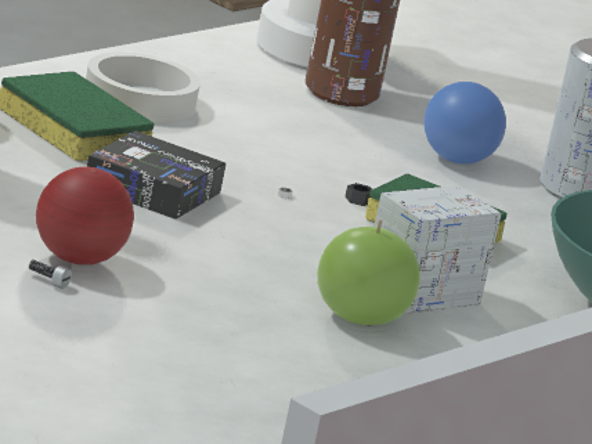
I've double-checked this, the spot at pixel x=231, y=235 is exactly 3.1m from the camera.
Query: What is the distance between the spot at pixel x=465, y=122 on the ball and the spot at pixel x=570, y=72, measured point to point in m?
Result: 0.11m.
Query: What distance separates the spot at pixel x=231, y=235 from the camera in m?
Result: 3.1m.
